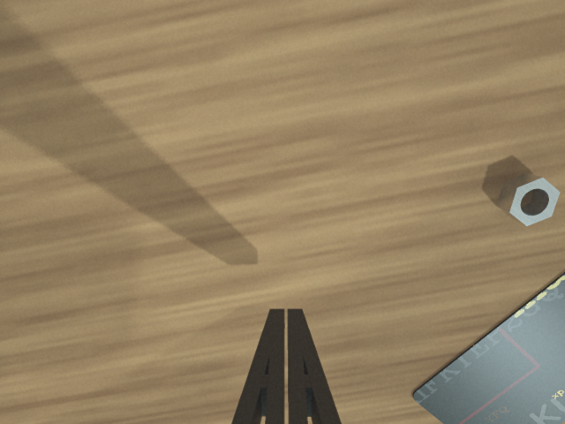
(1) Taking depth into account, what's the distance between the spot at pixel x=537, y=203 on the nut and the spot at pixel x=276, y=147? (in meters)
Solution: around 0.08 m
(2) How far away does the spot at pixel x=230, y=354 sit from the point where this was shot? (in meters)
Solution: around 0.125 m
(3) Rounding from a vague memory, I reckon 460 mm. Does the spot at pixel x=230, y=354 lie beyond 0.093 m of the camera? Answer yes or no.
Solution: yes
